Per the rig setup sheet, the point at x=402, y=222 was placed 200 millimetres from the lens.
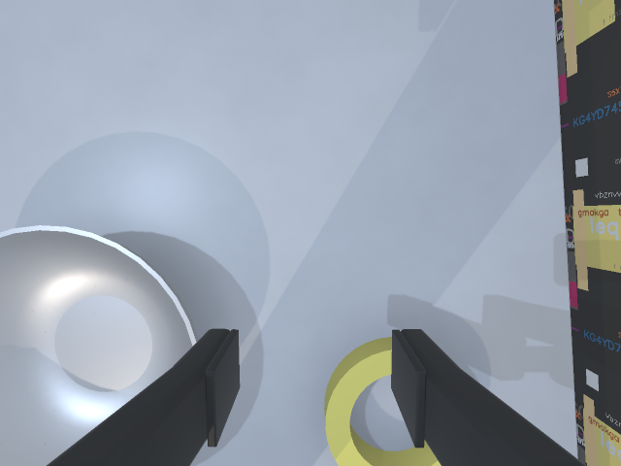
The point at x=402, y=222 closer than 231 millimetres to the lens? yep
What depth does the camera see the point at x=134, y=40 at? 196 millimetres.
